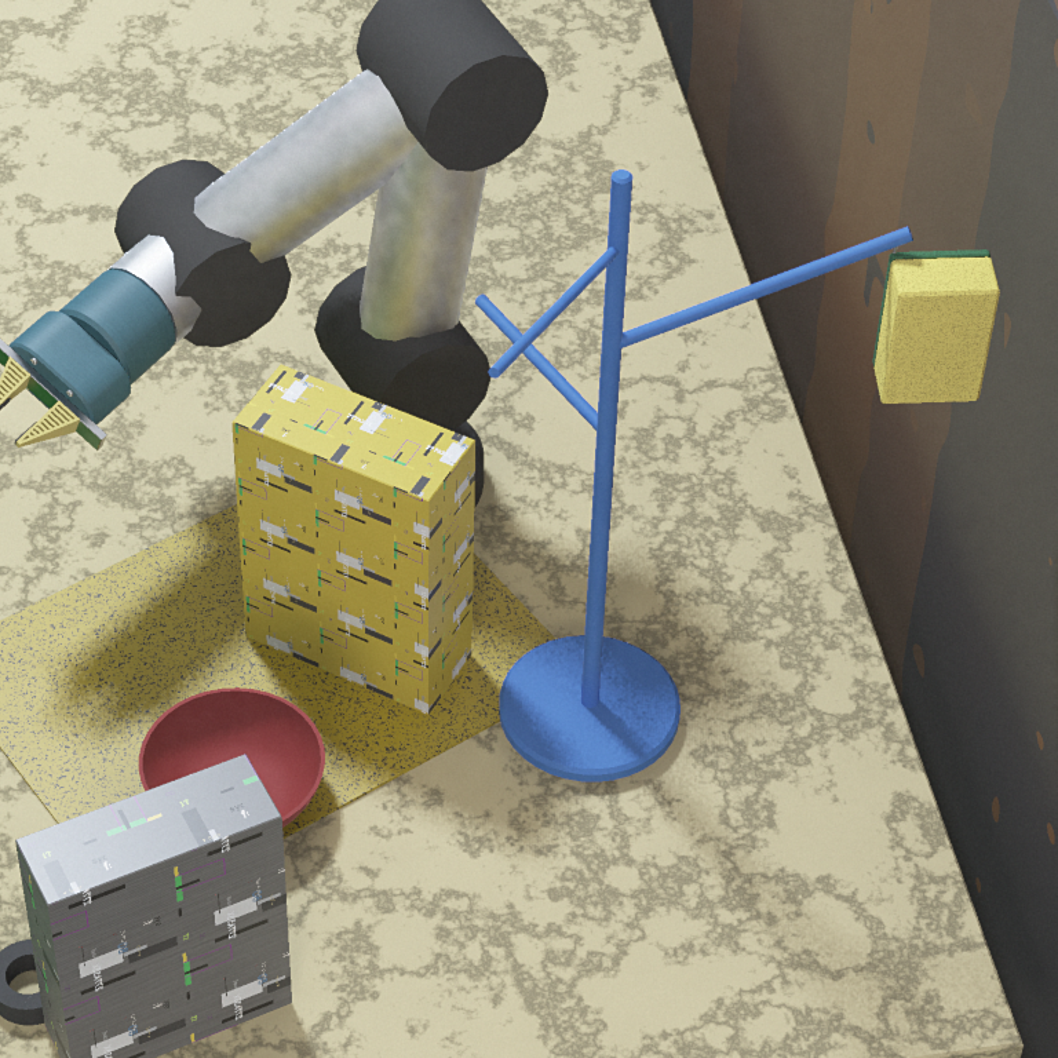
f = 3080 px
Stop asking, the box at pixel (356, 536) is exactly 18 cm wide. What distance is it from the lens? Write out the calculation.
True size ≈ 18.0 cm, as given
Opposite edges: (238, 493), (471, 585)
Size in pixels = sqrt((471 - 238)^2 + (585 - 493)^2) = 251 px
Depth = focal length * true size / size in pixels = 3080 * 18.0 / 251 = 220.9 cm
